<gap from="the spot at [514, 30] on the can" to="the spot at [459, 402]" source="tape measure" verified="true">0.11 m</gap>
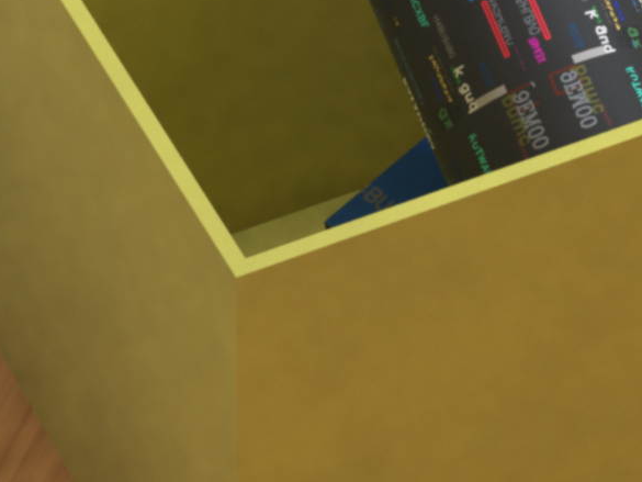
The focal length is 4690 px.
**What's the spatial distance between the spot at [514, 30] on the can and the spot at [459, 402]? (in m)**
0.11 m.

